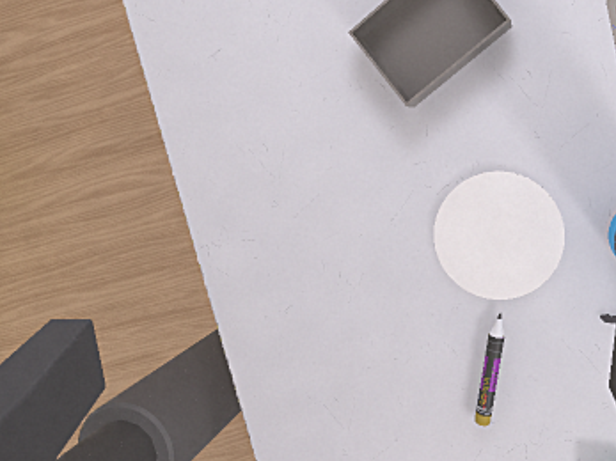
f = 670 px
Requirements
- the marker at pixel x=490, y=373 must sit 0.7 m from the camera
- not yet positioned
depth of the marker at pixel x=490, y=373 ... 0.507 m.
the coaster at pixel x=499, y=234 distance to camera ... 0.497 m.
